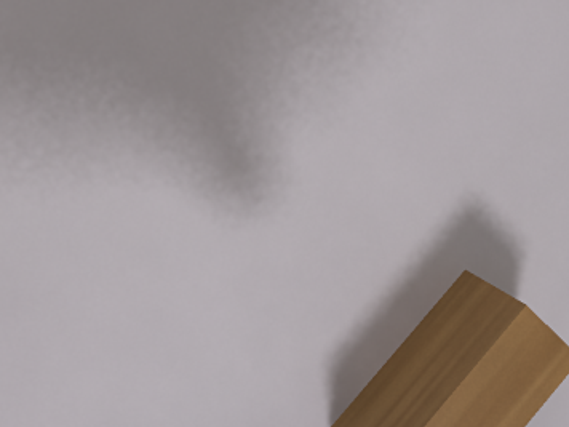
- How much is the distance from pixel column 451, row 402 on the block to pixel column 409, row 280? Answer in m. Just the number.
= 0.038
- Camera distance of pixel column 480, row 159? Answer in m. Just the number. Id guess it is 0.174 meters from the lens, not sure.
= 0.175
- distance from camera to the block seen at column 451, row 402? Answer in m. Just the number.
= 0.151
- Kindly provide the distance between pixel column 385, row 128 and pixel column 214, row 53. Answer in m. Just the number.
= 0.048
